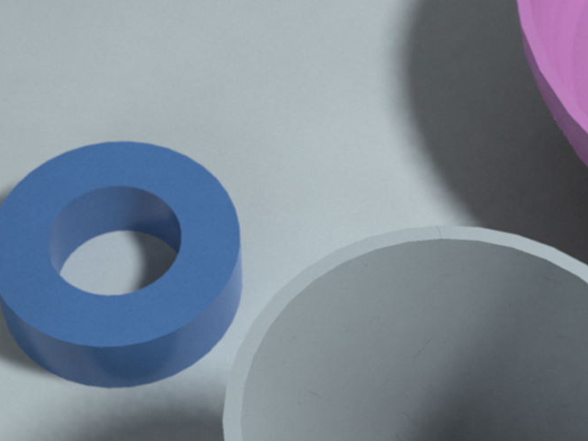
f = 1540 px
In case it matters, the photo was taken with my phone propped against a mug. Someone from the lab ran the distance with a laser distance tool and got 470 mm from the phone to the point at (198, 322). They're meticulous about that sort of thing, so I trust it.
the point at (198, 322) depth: 470 mm
